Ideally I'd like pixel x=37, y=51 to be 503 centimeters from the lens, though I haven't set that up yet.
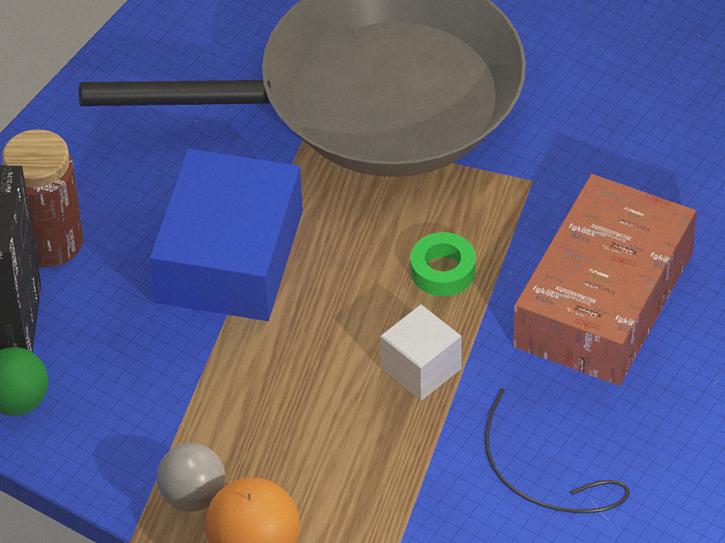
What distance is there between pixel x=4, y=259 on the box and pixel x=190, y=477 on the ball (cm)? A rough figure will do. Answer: 24 centimeters
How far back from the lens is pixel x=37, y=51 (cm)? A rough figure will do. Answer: Roughly 420 centimeters.
